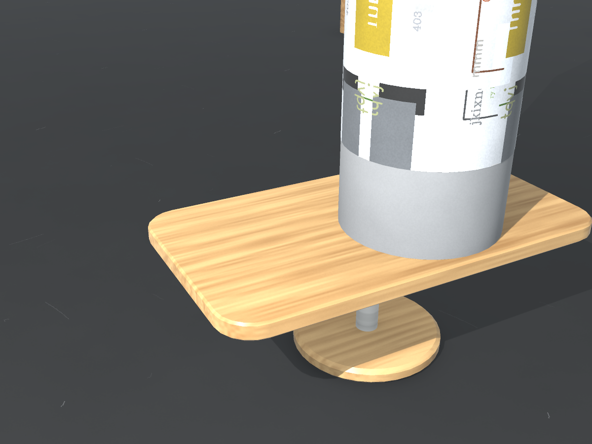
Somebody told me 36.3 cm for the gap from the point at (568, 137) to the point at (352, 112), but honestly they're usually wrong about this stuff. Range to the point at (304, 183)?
Close to 37.4 cm.

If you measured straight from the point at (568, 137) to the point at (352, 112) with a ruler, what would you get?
Roughly 41 cm in a straight line.

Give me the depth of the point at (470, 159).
Its depth is about 28.4 cm.

